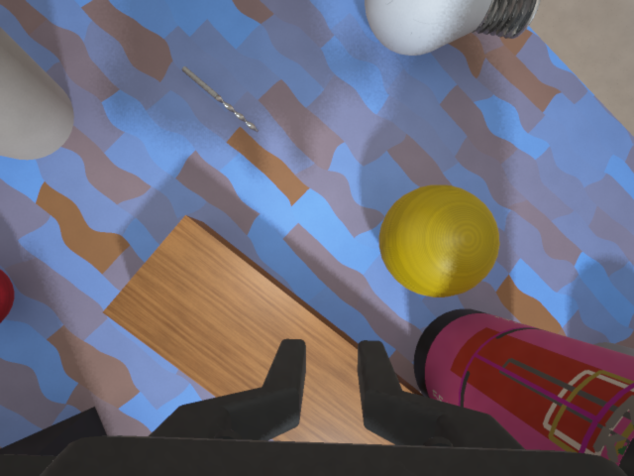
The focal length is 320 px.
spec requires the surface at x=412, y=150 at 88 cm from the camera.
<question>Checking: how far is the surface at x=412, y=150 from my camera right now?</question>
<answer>around 19.3 cm</answer>
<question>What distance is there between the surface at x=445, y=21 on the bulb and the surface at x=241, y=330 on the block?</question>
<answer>around 17.6 cm</answer>
